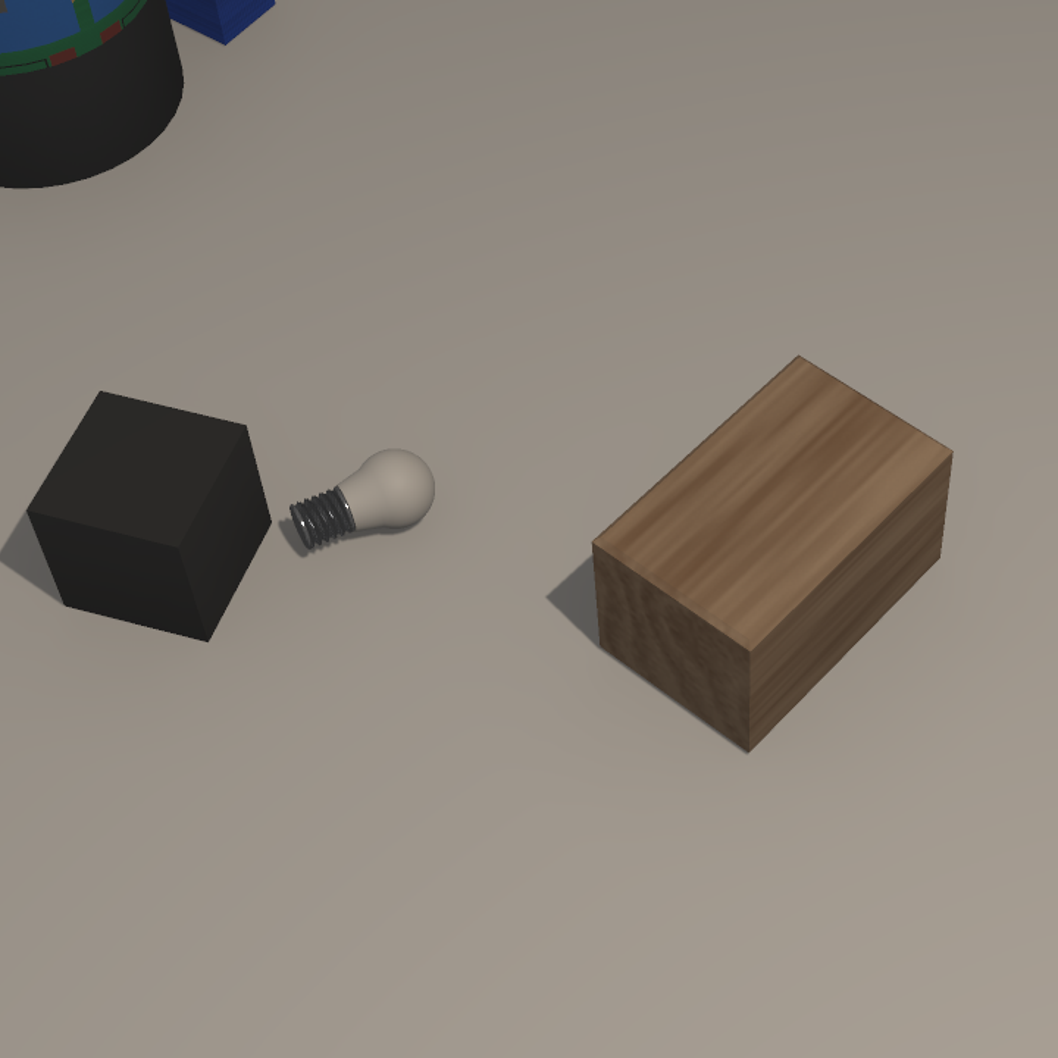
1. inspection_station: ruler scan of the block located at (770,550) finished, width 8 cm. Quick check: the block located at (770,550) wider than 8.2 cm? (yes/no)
No.
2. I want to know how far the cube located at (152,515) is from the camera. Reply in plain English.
Depth: 48.6 cm.
